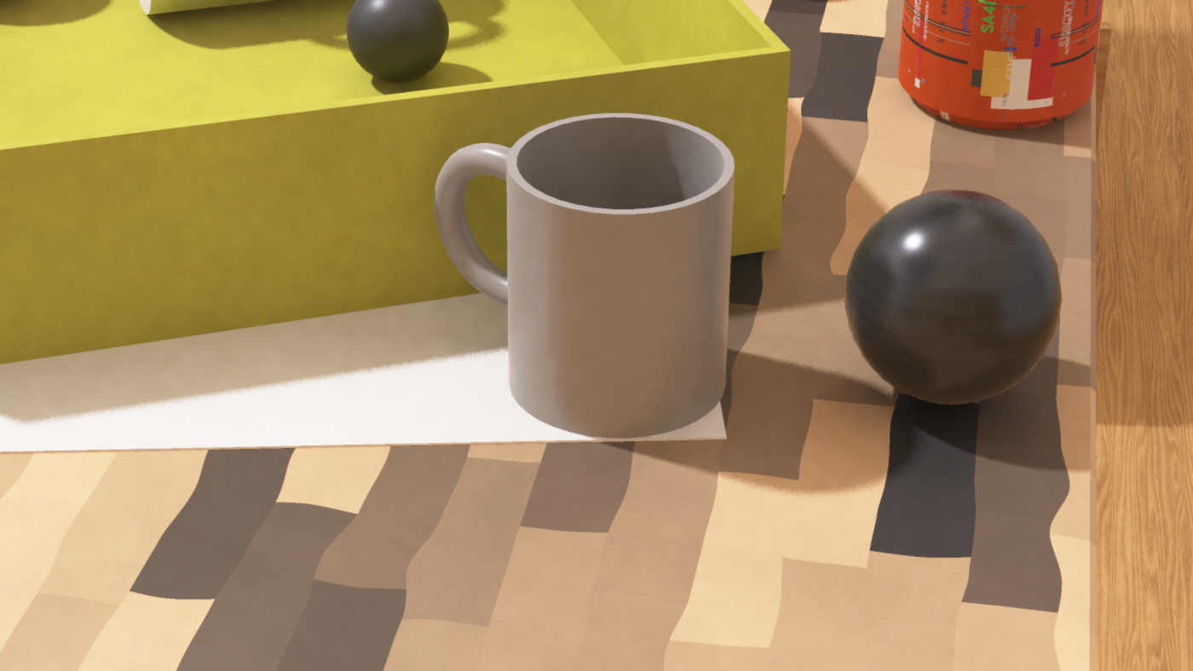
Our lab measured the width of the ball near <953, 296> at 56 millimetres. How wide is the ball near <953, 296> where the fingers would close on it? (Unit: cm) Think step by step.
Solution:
True size = 5.6 cm (as stated)
So the width is 5.6 cm.
